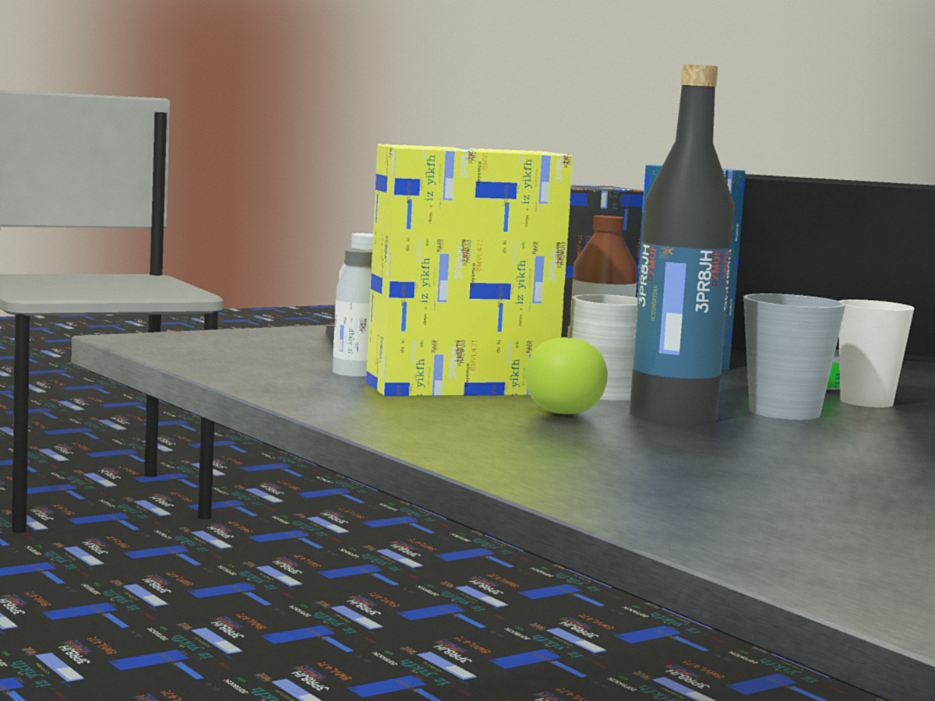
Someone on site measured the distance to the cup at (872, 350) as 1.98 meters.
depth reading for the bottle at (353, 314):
1.99 meters
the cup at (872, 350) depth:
1.98 meters
